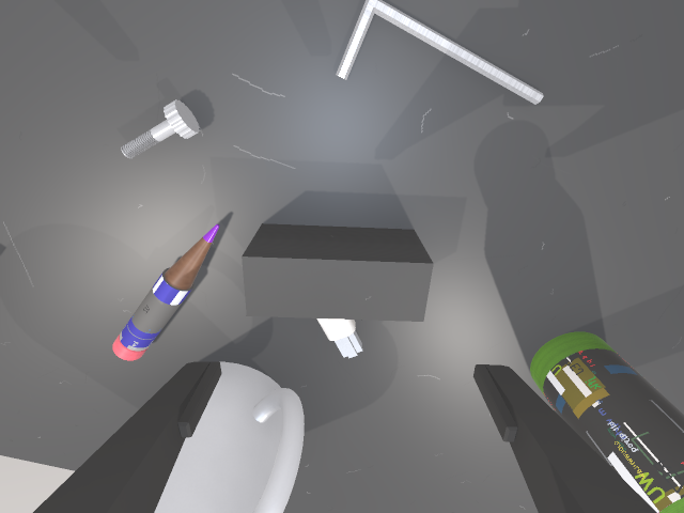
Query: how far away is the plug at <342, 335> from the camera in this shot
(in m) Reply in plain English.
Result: Roughly 0.183 m from the viewpoint.
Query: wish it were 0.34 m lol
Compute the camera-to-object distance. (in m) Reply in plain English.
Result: I'd estimate 0.183 m.
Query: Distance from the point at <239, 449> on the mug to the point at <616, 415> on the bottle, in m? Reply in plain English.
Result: ~0.173 m
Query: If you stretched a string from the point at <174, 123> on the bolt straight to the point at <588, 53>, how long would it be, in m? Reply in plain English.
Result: Close to 0.171 m.
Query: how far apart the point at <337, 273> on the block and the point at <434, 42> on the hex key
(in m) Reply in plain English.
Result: 0.099 m
